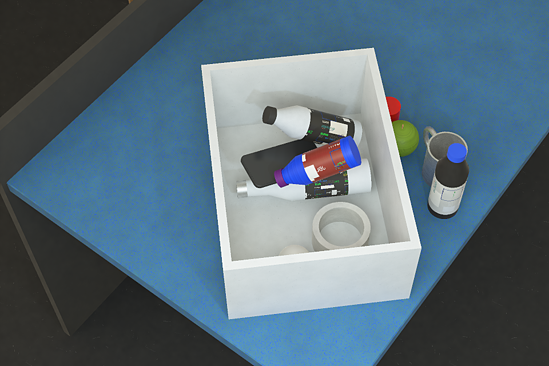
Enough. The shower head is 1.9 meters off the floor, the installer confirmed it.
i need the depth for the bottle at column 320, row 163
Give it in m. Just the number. 1.54
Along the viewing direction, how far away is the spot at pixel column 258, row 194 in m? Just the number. 1.66
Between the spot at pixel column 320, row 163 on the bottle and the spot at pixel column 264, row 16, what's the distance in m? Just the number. 0.5
